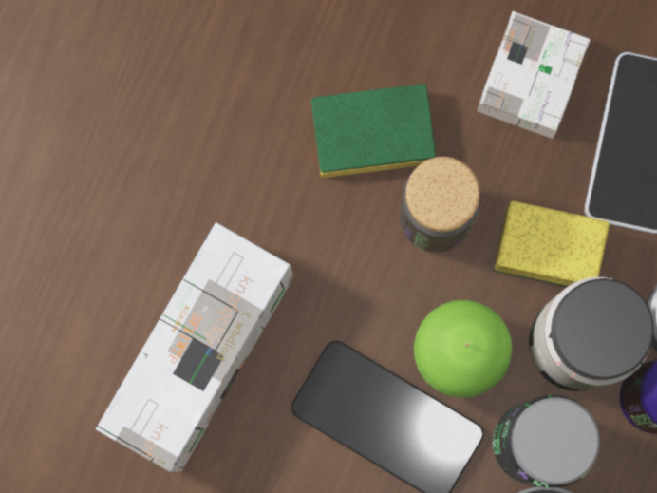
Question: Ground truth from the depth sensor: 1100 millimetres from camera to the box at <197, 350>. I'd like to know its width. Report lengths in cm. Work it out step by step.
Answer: Distance from the camera = 110.0 cm (your figure)
Edges: (156, 326), (237, 373)
Size in the image = √((237 − 156)² + (373 − 326)²) = 94 px
Focal length ≈ 1280 px
Actual size = distance from the camera × size in the image ÷ focal length = 110.0 × 94 ÷ 1280 = 8.1 cm
